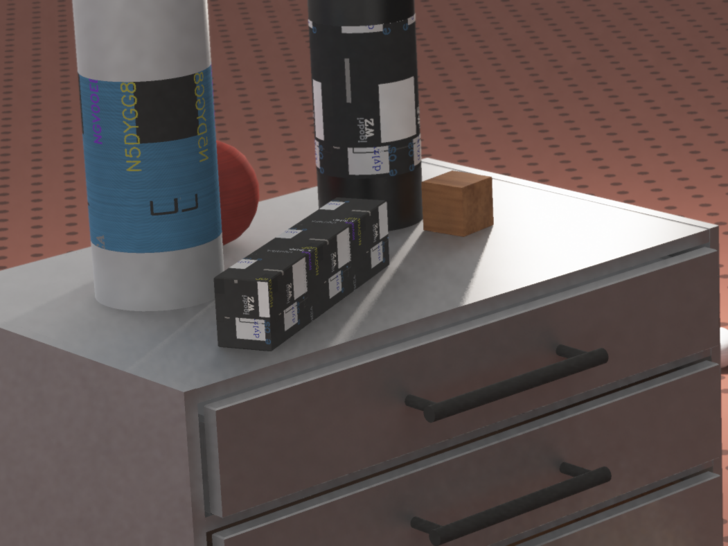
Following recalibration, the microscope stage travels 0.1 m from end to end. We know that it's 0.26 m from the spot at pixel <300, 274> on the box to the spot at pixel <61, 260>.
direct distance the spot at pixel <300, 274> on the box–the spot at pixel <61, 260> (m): 0.26
